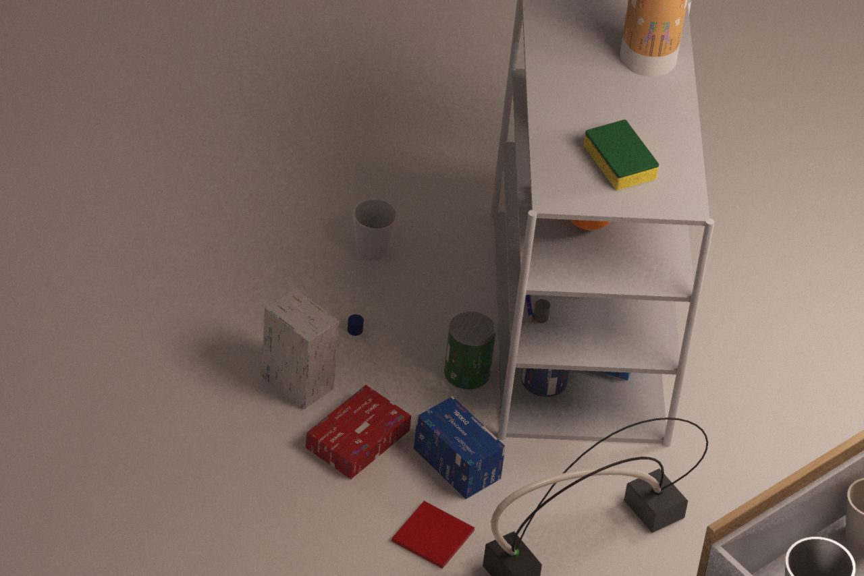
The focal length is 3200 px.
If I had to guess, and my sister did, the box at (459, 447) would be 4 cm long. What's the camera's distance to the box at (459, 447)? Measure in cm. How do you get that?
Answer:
Actual size ≈ 15.4 cm
Edge pixels: (423, 412), (495, 481)
Size in the image = √((495 − 423)² + (481 − 412)²) = 100 px
Distance = focal length × actual size ÷ size in the image = 3200 × 15.4 ÷ 100 = 492.8 cm
